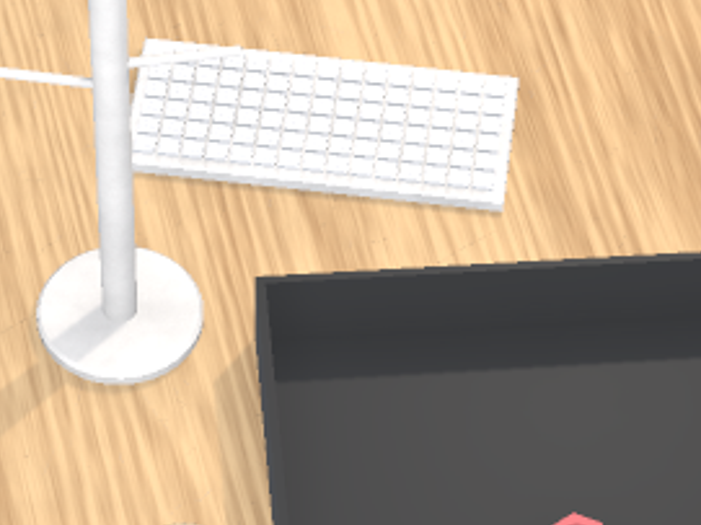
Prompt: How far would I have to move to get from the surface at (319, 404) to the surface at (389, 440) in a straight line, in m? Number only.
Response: 0.06

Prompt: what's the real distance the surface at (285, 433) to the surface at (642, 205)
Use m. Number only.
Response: 0.36

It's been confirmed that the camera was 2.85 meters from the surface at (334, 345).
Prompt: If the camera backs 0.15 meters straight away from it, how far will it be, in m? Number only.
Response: 3

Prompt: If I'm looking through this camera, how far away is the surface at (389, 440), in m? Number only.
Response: 2.8

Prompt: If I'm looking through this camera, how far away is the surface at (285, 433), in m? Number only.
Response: 2.8

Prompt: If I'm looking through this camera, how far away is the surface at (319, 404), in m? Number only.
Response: 2.82

